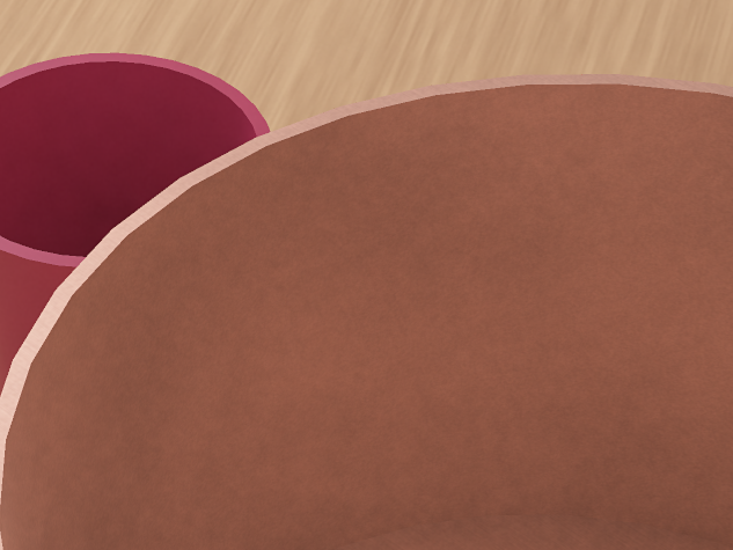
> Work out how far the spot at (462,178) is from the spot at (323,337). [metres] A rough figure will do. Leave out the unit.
0.04
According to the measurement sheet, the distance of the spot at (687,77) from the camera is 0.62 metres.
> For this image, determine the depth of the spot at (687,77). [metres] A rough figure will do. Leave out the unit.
0.62
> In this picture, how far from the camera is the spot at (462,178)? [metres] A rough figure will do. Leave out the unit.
0.43
